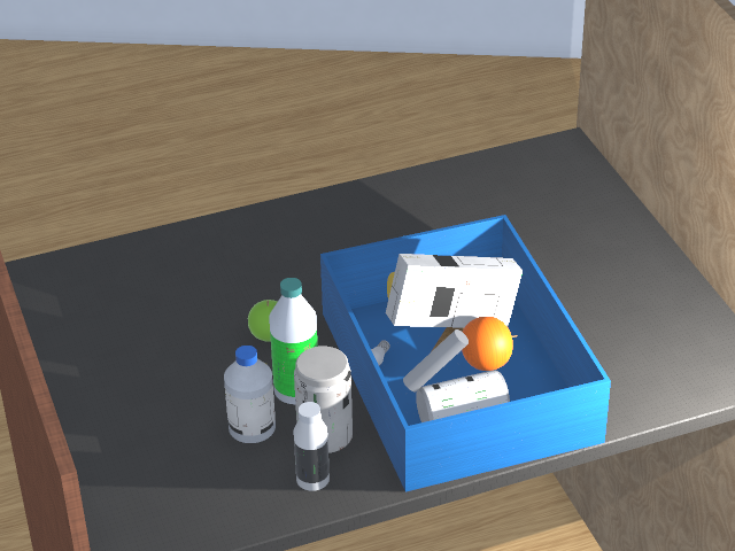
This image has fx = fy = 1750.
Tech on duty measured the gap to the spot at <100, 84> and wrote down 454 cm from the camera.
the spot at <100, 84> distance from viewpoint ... 454 cm
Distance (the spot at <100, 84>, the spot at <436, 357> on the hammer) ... 244 cm
